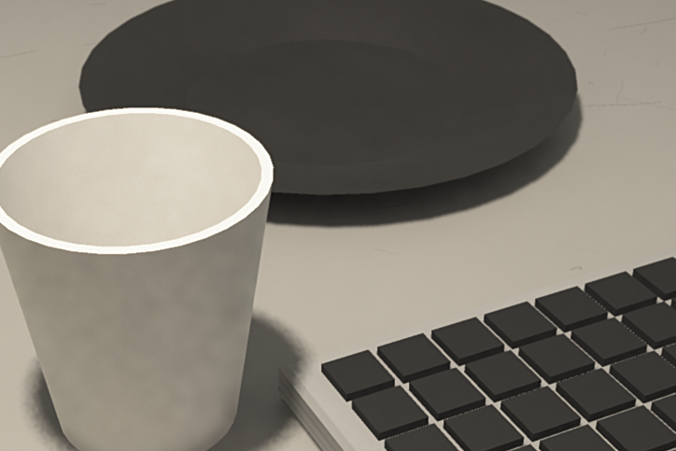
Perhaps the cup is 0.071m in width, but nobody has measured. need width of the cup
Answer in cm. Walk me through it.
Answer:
Depth ~ 35.4 cm
Edges: (26, 322), (261, 244)
Size in the image = sqrt((261 - 26)**2 + (322 - 244)**2) = 248 px
Focal length ~ 1310 px
Real size = depth * size in the image / focal length = 35.4 * 248 / 1310 = 6.7 cm
